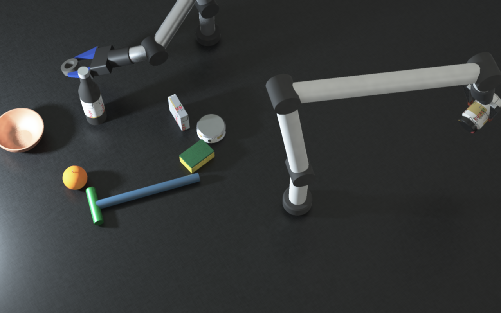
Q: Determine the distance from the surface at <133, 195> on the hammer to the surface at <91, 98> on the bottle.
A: 0.3 m
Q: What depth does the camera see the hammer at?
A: 2.34 m
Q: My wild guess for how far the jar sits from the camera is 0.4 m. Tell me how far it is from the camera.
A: 2.17 m
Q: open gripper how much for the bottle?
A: 0.06 m
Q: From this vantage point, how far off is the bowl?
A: 2.47 m
